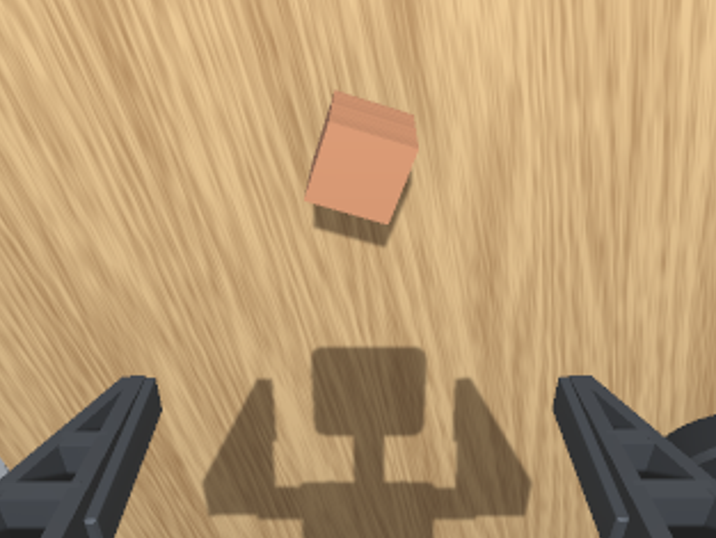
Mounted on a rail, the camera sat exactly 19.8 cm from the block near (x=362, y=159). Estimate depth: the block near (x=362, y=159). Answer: 19.8 cm
